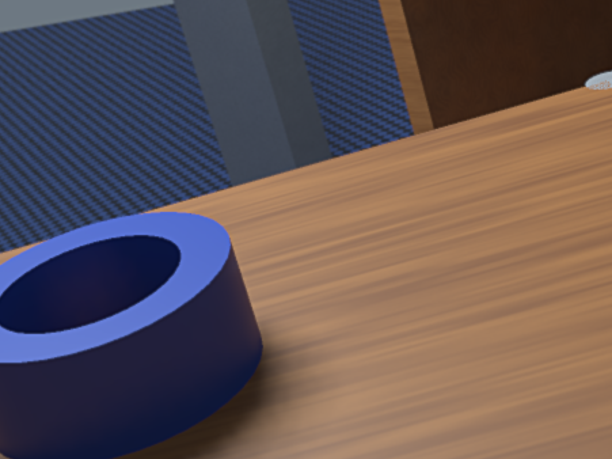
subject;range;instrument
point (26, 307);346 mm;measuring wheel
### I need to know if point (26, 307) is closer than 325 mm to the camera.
no

